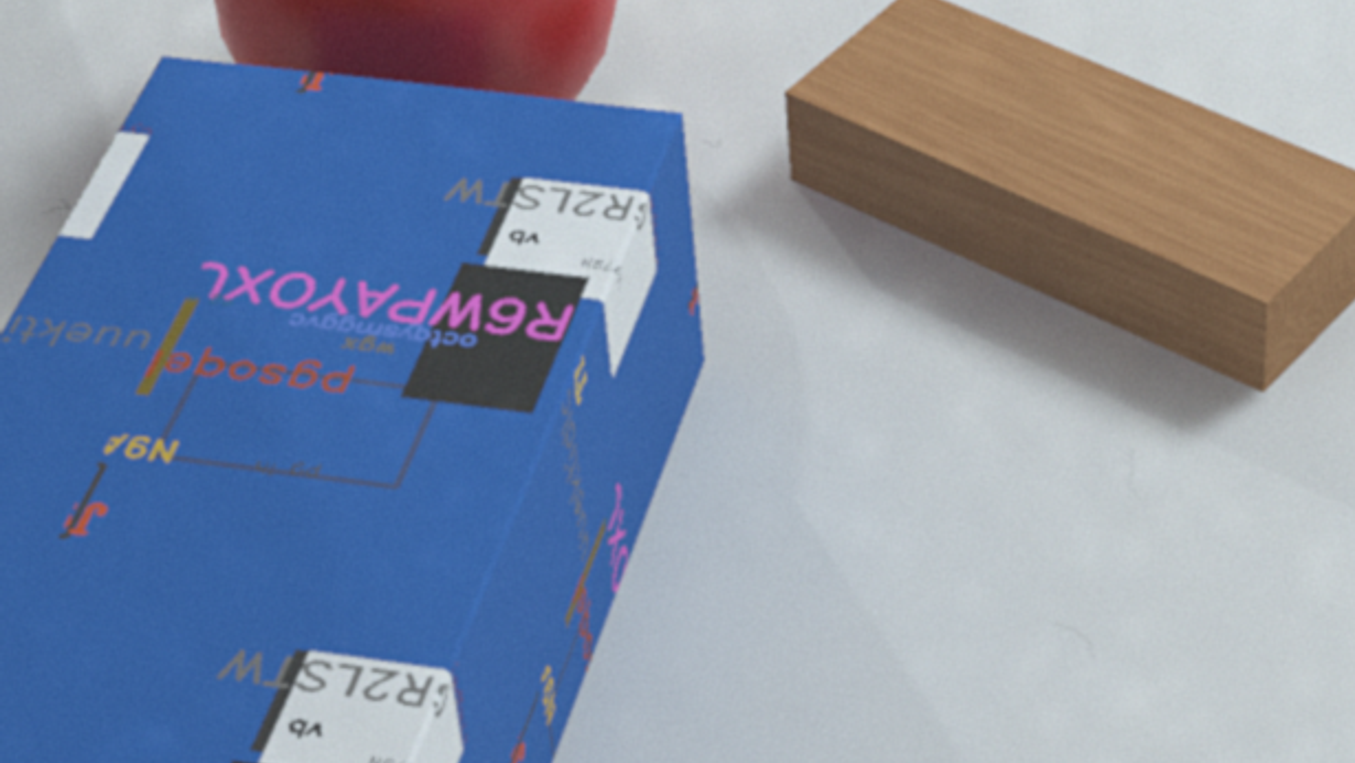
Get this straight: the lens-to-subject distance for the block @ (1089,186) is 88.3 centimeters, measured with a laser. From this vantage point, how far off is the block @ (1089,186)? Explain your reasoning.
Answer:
Depth = 88.3 cm (from the question)
There's nothing to calculate: the depth is 88.3 cm.
